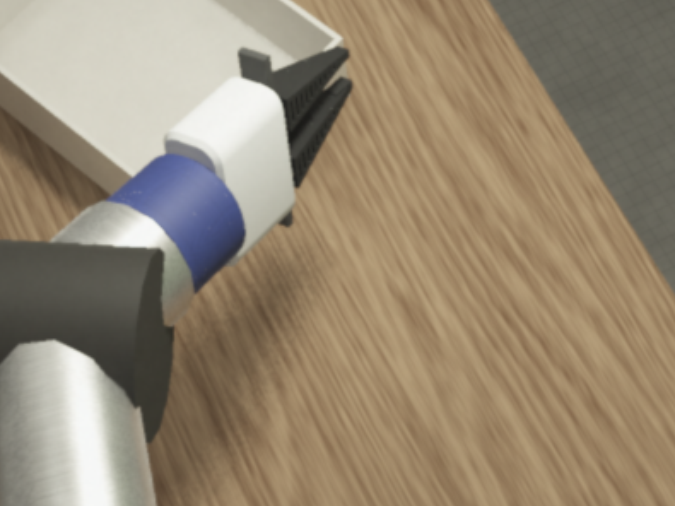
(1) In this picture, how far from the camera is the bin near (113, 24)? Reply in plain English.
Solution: Roughly 53.9 inches from the viewpoint.
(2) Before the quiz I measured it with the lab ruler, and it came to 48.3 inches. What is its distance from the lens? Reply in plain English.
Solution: Depth: 48.3 inches.
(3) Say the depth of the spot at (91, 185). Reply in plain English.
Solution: It's 46.4 inches away.
